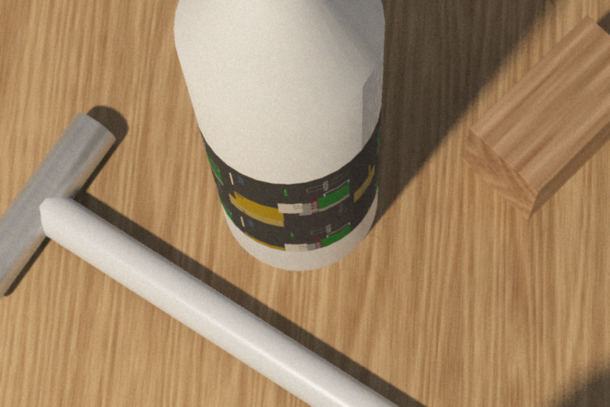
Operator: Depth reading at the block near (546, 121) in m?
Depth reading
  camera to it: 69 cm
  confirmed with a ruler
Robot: 0.69 m
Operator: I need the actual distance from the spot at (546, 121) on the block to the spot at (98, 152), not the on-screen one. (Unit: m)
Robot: 0.216 m
